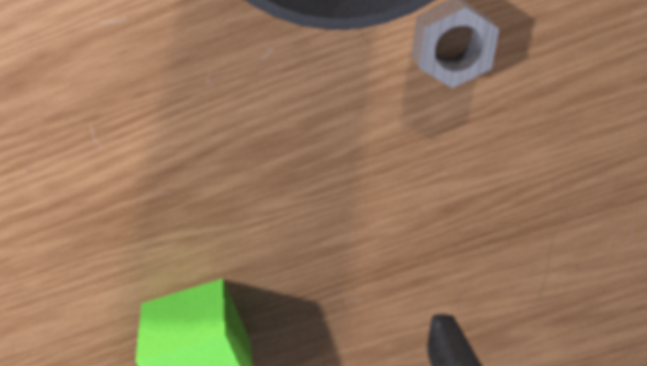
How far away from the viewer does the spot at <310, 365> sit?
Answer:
Depth: 0.389 m.
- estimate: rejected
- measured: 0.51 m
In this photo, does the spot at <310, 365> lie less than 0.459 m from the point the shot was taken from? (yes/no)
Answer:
No.
